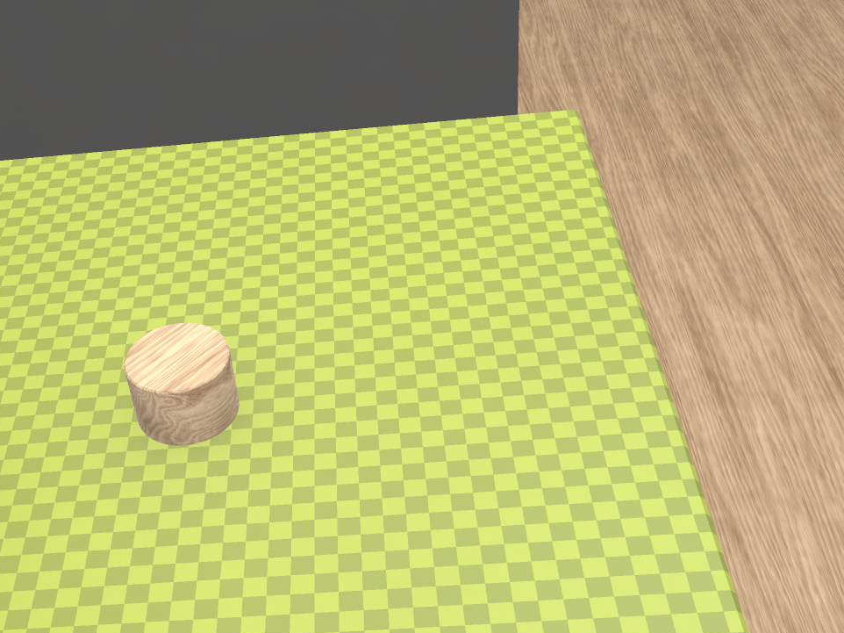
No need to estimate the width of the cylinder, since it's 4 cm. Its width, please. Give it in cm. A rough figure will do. 4 cm
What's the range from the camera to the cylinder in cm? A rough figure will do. 45 cm
